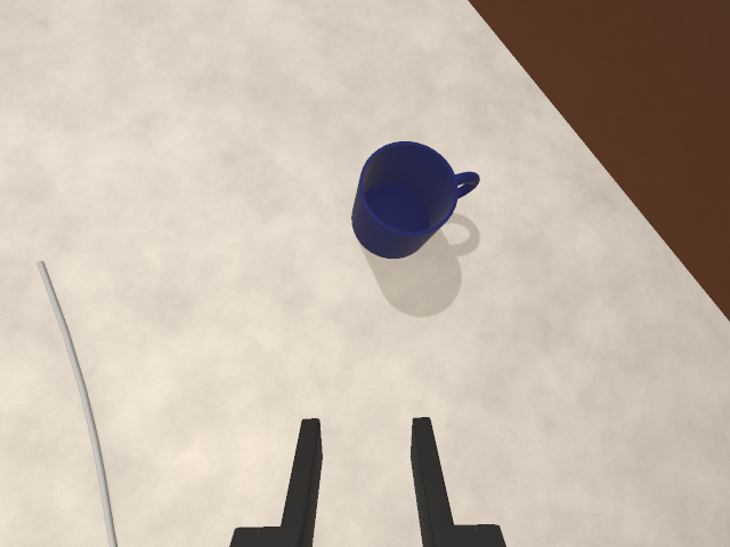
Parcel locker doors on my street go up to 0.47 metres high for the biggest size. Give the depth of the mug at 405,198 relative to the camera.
I'd say 0.381 metres.
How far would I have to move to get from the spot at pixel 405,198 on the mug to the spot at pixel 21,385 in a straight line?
I get 0.381 metres.
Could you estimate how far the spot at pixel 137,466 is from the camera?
I'd estimate 0.309 metres.
